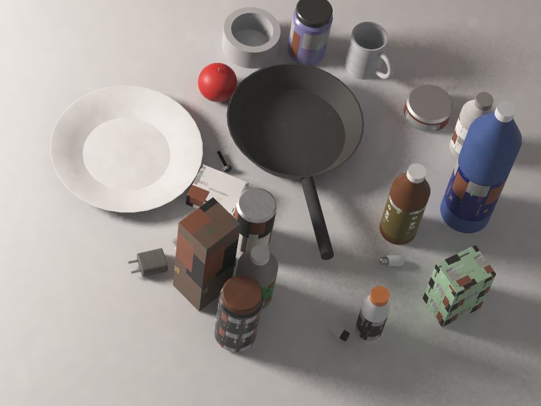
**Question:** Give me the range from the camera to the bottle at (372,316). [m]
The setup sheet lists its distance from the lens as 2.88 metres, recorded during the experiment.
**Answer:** 2.88 metres

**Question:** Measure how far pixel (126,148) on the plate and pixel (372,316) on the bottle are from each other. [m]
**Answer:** 0.66 metres

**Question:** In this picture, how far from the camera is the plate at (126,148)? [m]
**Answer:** 3.16 metres

